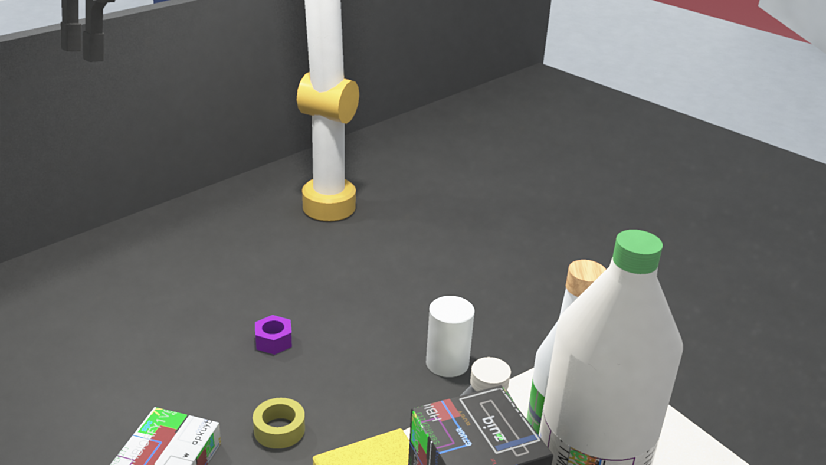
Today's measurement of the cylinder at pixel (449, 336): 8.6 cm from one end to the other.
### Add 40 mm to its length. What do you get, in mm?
126 mm

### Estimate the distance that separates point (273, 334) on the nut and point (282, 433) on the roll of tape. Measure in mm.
roughly 148 mm

